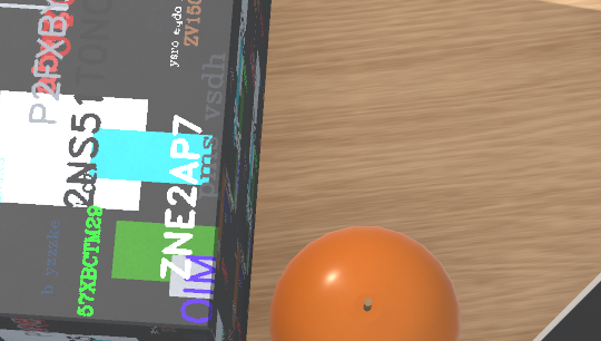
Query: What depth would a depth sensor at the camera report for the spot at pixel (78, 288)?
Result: About 46 cm
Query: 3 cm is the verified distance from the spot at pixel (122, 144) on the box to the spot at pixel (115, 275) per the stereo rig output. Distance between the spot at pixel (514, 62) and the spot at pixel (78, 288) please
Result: About 24 cm
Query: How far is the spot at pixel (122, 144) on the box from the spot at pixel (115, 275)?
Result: 3 cm
